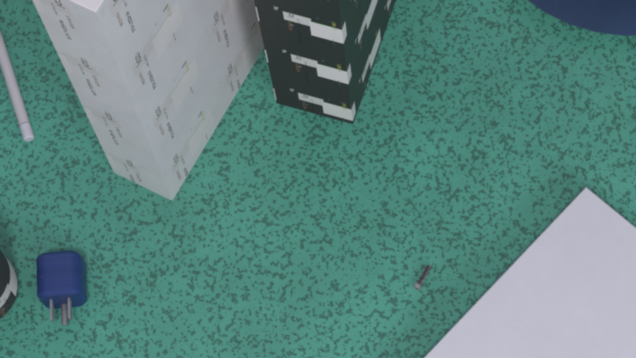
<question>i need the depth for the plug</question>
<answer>~46.8in</answer>
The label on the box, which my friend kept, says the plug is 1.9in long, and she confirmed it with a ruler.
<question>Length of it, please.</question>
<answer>1.9in</answer>
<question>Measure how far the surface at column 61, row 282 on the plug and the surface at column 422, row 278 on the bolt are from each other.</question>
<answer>~9.3in</answer>
